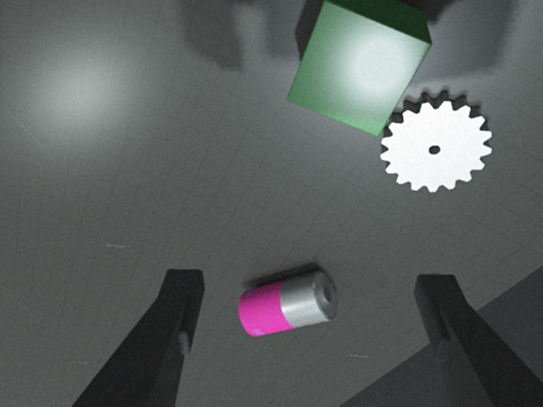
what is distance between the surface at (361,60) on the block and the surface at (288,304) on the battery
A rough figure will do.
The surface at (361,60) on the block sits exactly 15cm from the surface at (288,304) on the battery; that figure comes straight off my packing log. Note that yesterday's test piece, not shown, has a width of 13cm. 15cm
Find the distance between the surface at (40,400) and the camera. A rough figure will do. ~48cm
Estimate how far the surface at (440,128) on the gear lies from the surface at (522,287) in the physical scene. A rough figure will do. ~120cm
